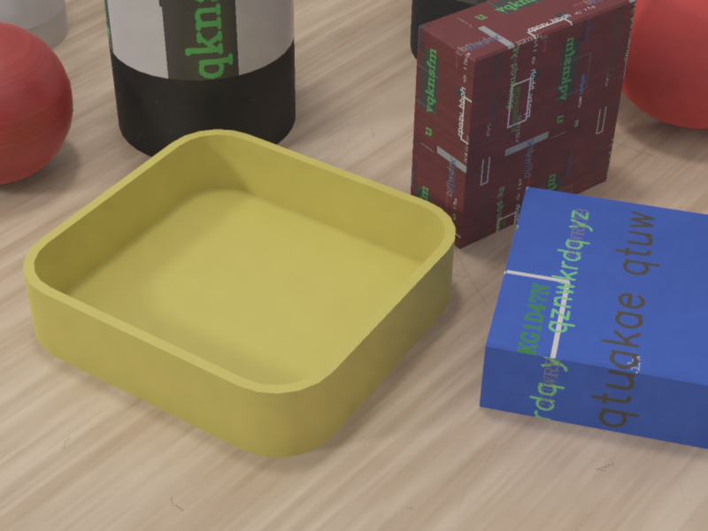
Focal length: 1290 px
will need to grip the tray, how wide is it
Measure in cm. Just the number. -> 12.4
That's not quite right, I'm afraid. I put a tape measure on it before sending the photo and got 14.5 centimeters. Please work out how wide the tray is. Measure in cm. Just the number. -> 14.5
